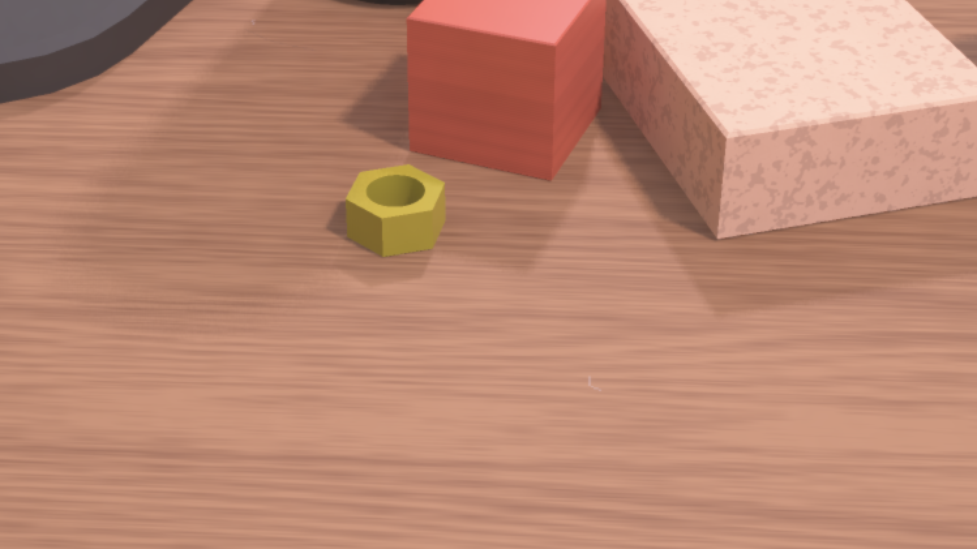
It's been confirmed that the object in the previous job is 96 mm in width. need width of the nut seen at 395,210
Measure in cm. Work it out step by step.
Distance from the camera ≈ 38.8 cm
Endpoints: (346, 210), (444, 210)
Span in pixels = 444 − 346 = 98 px
Focal length ≈ 1800 px
Actual span = distance from the camera × span in pixels ÷ focal length = 38.8 × 98 ÷ 1800 = 2.1 cm
